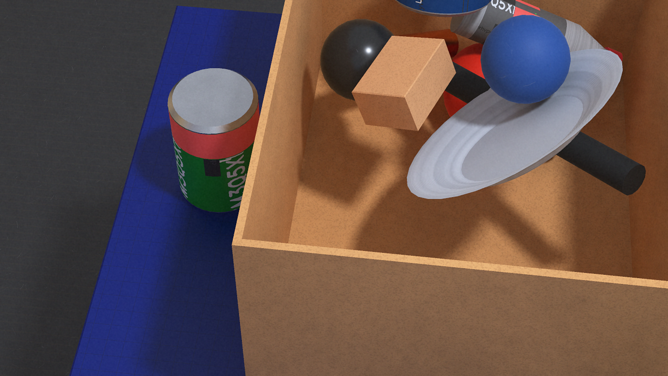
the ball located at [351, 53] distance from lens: 36.5 inches
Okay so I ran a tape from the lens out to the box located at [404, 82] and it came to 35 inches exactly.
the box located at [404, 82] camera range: 35 inches
